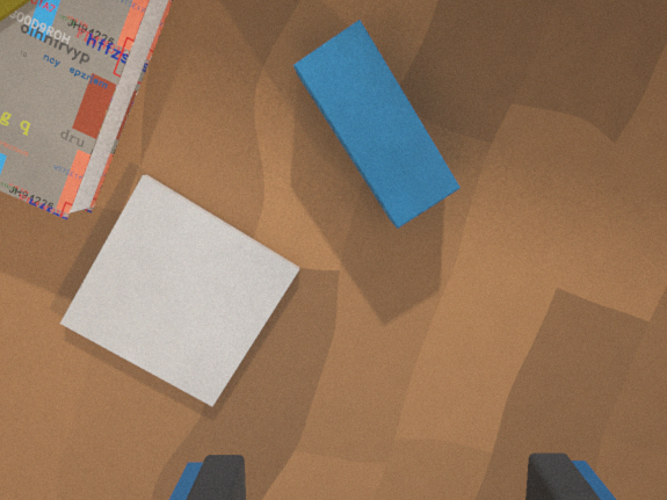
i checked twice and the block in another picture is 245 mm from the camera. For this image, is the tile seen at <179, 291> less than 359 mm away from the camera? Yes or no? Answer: yes
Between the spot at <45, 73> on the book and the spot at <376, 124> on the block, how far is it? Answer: roughly 141 mm
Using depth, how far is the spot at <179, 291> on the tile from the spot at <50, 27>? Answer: roughly 127 mm
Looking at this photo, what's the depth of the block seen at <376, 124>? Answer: roughly 224 mm
